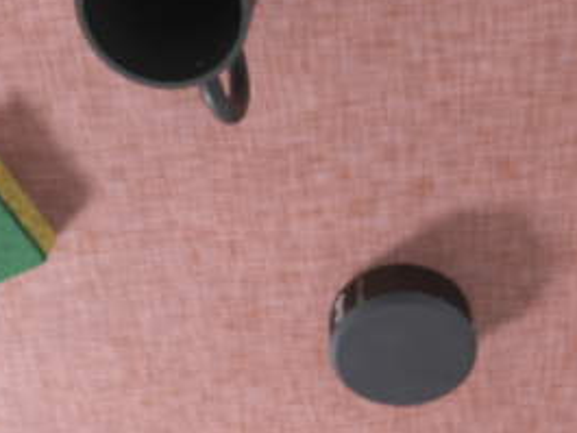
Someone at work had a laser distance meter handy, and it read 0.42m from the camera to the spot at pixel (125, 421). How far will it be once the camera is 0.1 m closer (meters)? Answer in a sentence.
Going by the figure you gave, it's 0.32 m.
